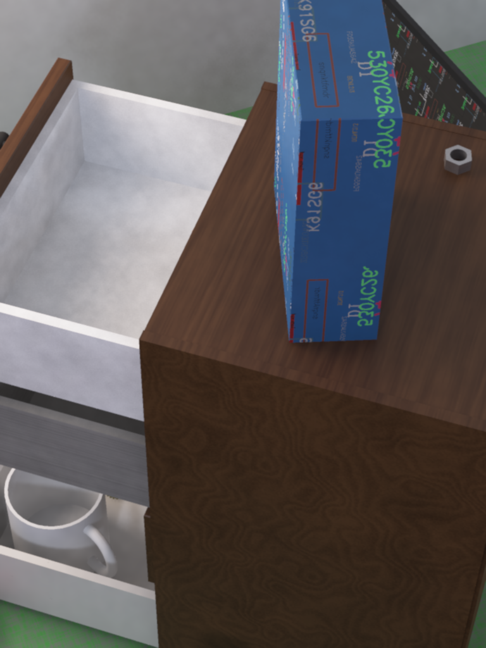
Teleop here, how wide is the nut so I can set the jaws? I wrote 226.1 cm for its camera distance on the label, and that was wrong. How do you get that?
Distance from the camera: about 116.8 cm
Edge pixels: (444, 159), (471, 159)
Apparent span = 471 - 444 = 27 px
Focal length: about 1570 px
Physical span = distance from the camera * apparent span / focal length = 116.8 * 27 / 1570 = 2.0 cm
